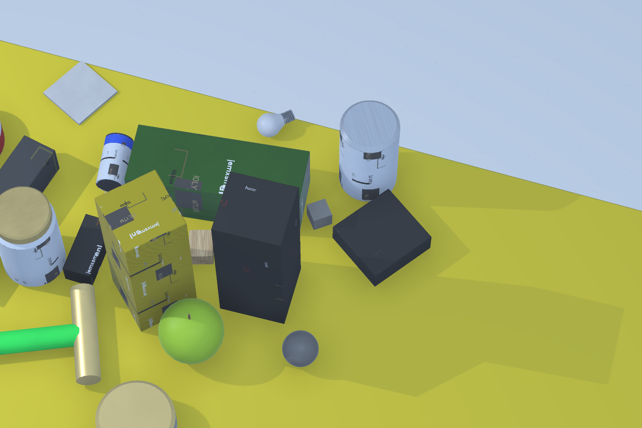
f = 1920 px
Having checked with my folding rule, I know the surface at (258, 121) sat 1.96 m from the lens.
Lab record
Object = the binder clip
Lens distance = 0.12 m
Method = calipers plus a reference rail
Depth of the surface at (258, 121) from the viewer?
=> 1.96 m
